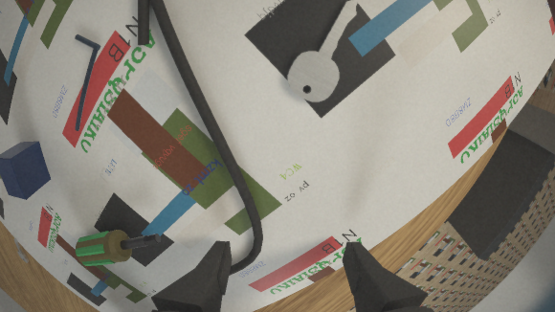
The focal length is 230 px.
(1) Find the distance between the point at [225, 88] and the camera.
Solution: ~106 mm
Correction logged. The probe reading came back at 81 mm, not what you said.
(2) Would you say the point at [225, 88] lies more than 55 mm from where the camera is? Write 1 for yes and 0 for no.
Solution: 1
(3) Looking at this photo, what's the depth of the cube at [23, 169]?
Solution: ~71 mm
